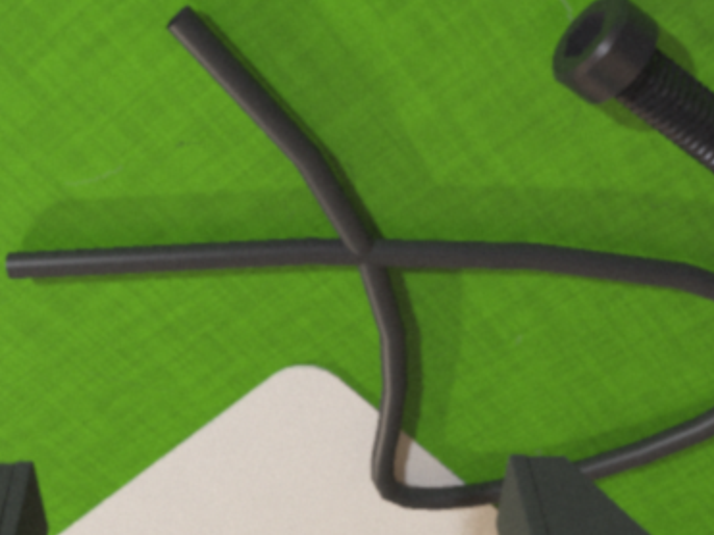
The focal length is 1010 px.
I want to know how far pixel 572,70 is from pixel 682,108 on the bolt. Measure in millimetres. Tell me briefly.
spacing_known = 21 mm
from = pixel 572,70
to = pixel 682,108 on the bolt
You said it's 21 mm.
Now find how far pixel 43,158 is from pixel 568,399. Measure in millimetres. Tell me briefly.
123 mm
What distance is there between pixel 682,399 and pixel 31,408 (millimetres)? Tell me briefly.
145 mm
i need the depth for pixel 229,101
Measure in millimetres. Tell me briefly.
The camera is 184 mm from pixel 229,101.
